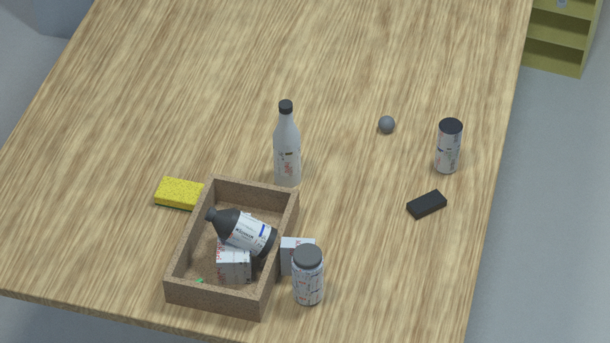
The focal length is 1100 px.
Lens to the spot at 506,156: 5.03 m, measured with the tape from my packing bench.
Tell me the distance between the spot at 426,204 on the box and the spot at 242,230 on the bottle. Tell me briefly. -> Straight line: 0.6 m.
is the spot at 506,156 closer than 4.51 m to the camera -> No.
